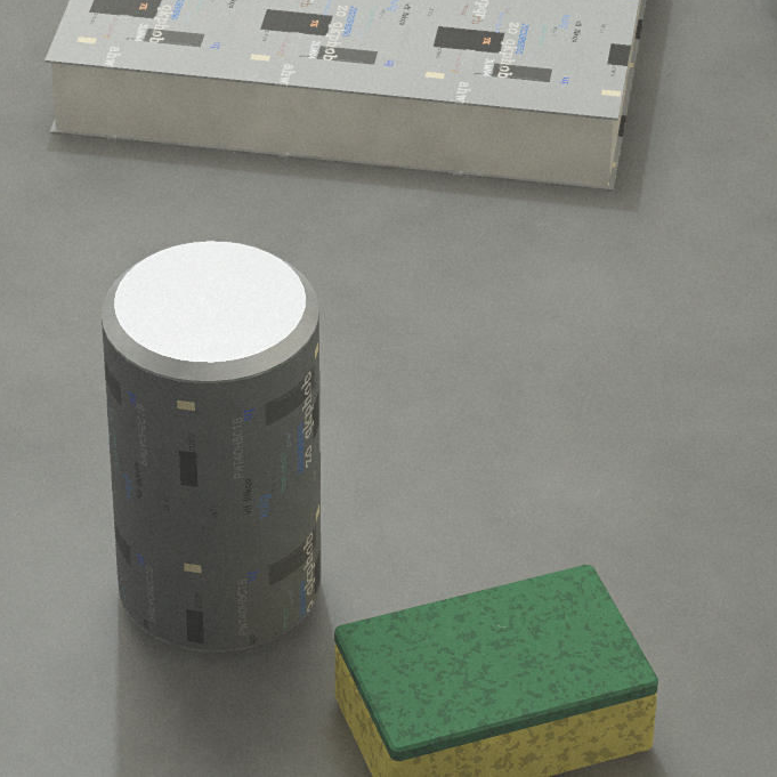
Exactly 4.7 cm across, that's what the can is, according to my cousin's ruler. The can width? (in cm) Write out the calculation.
Real size = 4.7 cm (from the question)
So the width is 4.7 cm.
